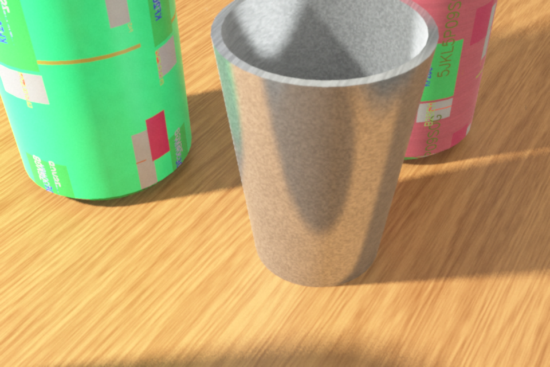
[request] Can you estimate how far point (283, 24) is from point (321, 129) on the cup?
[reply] Approximately 2.3 inches
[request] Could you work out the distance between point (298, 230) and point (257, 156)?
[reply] Approximately 1.2 inches
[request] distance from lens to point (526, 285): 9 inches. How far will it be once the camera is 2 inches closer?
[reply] 7 inches
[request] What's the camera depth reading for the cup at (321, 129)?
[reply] Approximately 7 inches
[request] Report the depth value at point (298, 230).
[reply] Approximately 8.2 inches
